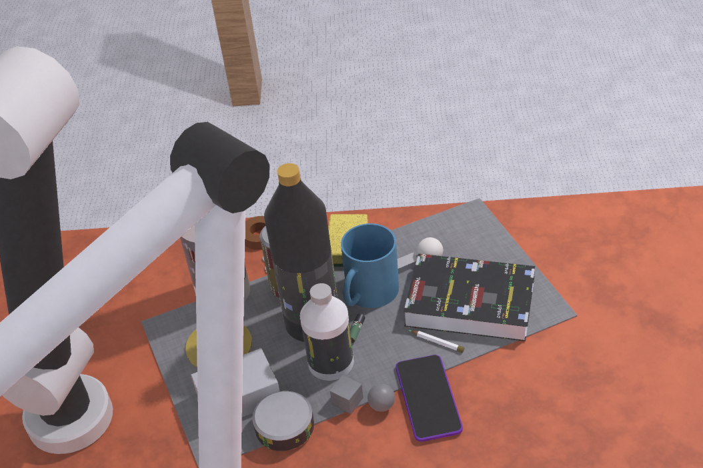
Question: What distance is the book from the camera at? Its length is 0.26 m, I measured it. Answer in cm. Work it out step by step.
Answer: Actual size: about 26.0 cm (your figure)
Edge pixels: (409, 289), (530, 303)
Size in the image = sqrt((530 - 409)^2 + (303 - 289)^2) = 122 px
Focal length: about 980 px
Depth = focal length * actual size / size in the image = 980 * 26.0 / 122 = 208.9 cm
